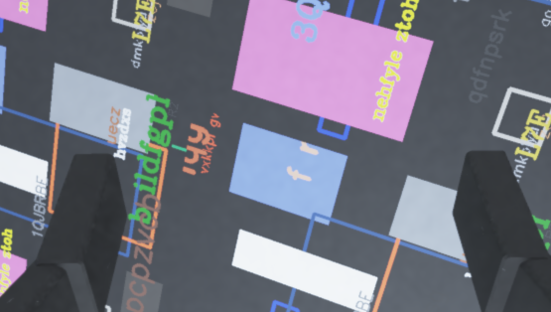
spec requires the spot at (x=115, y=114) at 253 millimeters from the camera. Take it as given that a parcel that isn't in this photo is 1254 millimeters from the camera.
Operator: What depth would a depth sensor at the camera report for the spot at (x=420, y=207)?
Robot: 278 millimeters.
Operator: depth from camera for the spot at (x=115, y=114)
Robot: 308 millimeters.
